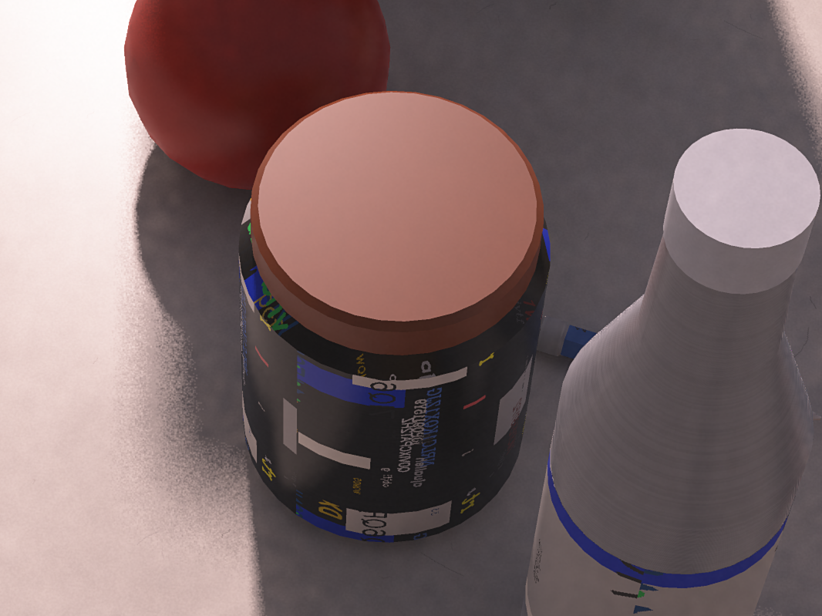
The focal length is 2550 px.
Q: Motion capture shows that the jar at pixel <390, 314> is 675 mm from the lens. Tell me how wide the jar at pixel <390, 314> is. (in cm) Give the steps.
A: Depth ≈ 67.5 cm (given)
Edges: (240, 310), (540, 322)
Size in the image = sqrt((540 - 240)^2 + (322 - 310)^2) = 300 px
Physical size = depth * size in the image / focal length = 67.5 * 300 / 2550 = 7.9 cm
